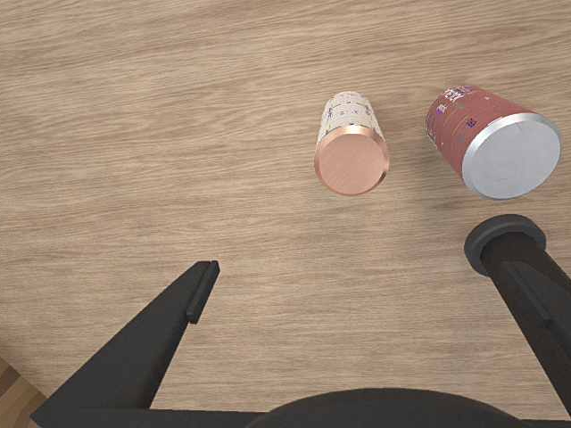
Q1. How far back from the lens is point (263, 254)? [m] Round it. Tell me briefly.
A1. 0.44m from the camera.

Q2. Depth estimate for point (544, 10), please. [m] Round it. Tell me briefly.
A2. Its depth is about 0.24m.

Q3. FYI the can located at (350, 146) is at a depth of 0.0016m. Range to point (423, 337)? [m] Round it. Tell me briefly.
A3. I'd estimate 0.48m.

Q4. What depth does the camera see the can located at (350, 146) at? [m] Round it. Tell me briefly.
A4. About 0.2m, going by the photo. Is 0.0016m a typo?

